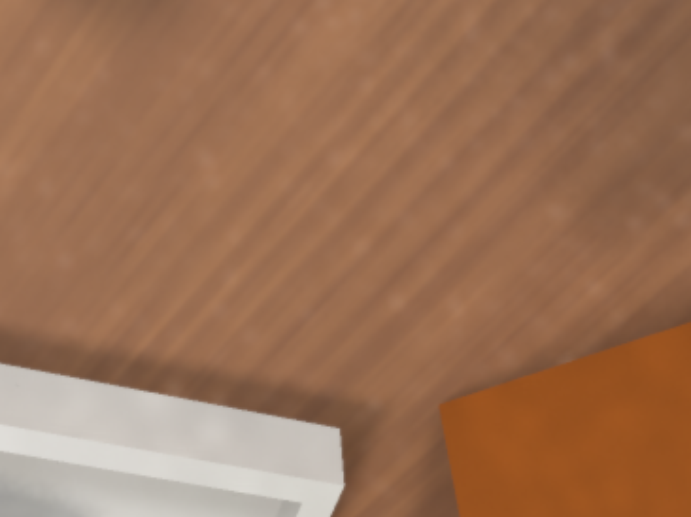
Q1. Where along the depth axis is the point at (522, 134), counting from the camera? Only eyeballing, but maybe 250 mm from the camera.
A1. 160 mm or so.

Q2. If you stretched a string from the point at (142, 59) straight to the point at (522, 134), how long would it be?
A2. Straight line: 55 mm.

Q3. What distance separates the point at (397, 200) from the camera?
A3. About 166 mm from the camera.

